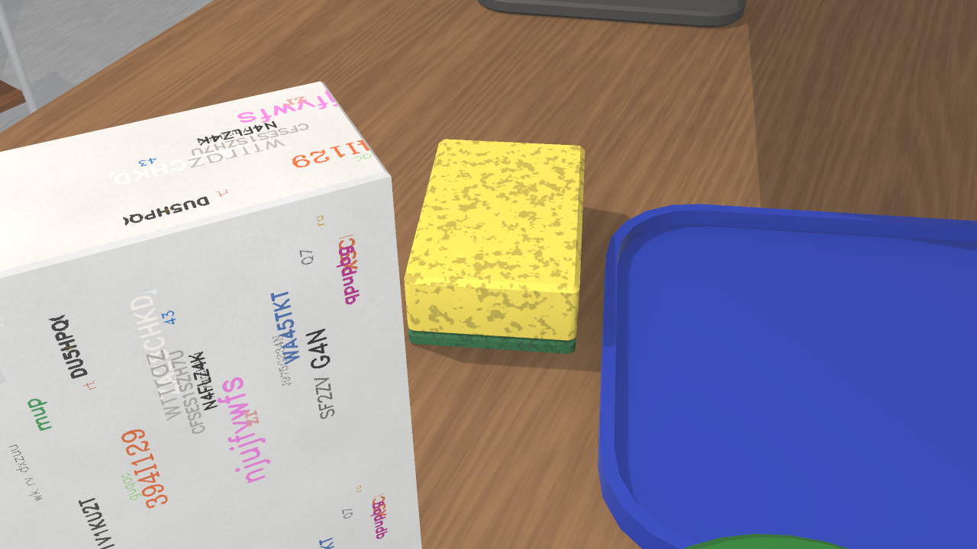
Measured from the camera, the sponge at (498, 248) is 14.3 inches away.
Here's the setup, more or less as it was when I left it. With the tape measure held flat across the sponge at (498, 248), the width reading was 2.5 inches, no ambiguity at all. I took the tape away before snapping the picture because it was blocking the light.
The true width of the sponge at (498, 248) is 2.5 inches.
